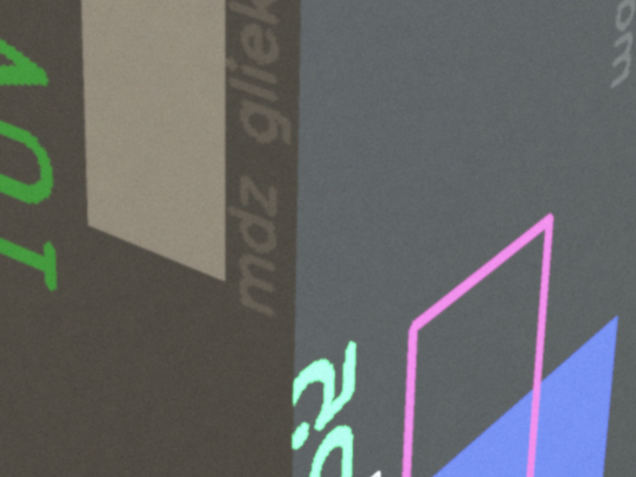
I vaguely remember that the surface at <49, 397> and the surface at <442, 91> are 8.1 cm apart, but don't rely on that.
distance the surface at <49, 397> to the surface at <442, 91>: 6.6 cm
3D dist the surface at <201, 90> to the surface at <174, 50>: 0.5 cm
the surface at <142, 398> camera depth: 32.1 cm
